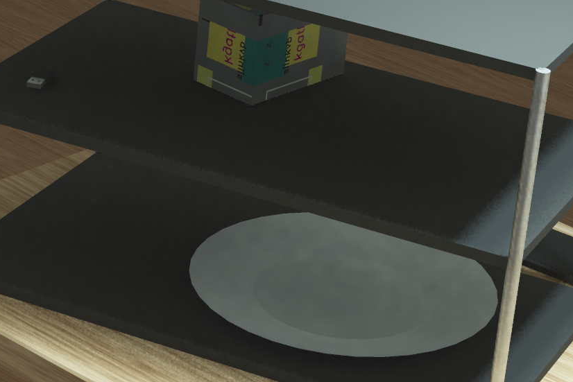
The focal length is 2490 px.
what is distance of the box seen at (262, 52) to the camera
2.02 m or so.
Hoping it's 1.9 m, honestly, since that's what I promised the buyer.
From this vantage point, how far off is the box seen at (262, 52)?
Its depth is about 2.02 m.
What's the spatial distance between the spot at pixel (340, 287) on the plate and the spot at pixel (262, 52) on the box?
Just about 0.21 m.
